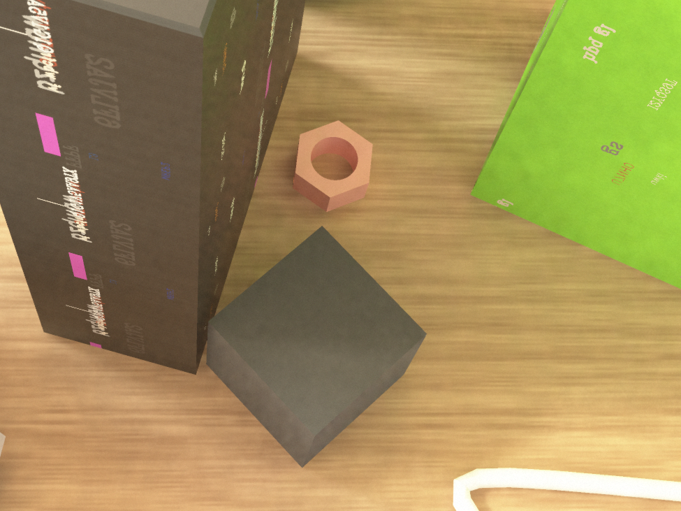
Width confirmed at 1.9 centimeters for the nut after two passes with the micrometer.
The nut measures 1.9 centimeters across.
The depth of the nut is 34.4 centimeters.
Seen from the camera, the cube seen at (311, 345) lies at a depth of 29.4 centimeters.
